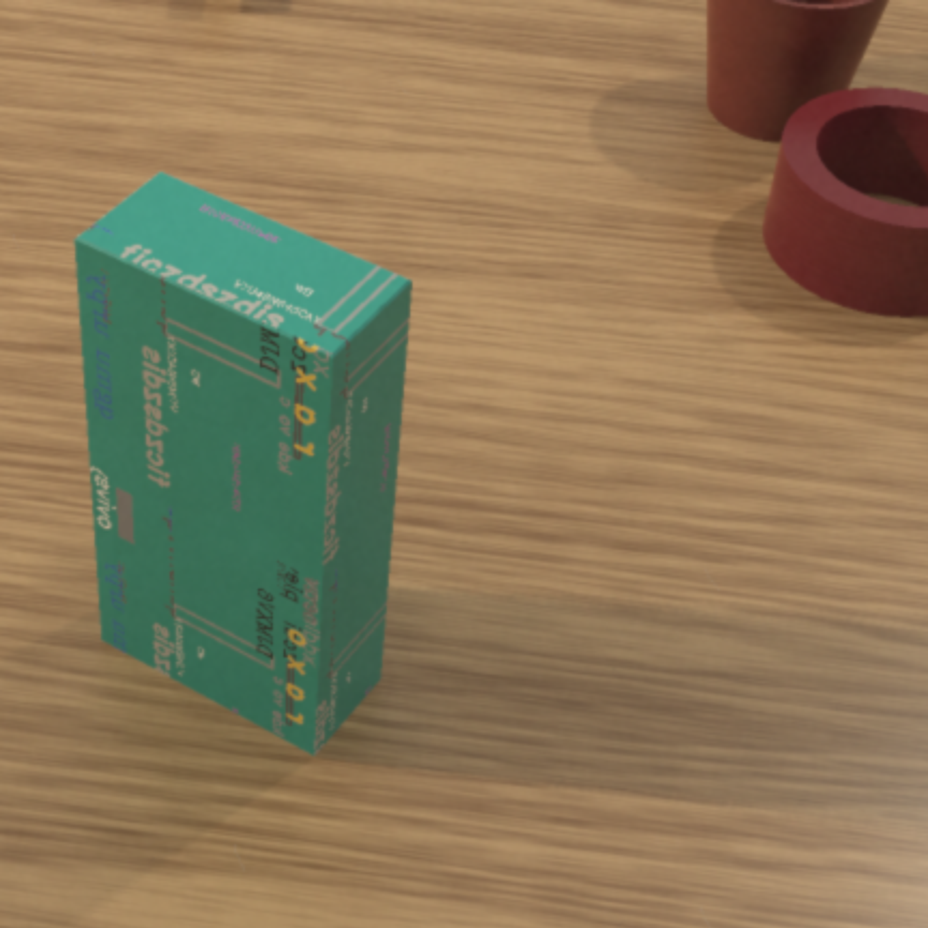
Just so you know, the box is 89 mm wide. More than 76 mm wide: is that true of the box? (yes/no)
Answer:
Yes
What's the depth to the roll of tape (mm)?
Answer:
821
